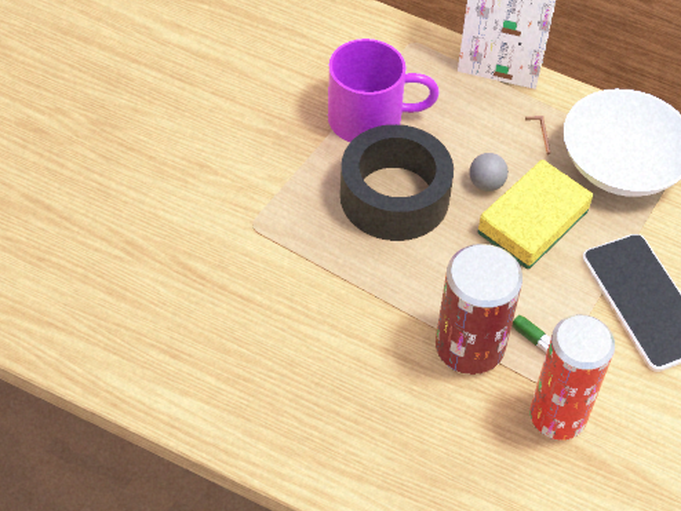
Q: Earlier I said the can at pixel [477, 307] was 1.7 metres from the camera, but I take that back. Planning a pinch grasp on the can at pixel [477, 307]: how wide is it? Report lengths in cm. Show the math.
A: Distance ≈ 107.3 cm
Edges: (441, 303), (513, 315)
Size in the image = √((513 − 441)² + (315 − 303)²) = 73 px
Focal length ≈ 1240 px
Actual size = distance × size in the image / focal length = 107.3 × 73 / 1240 = 6.3 cm
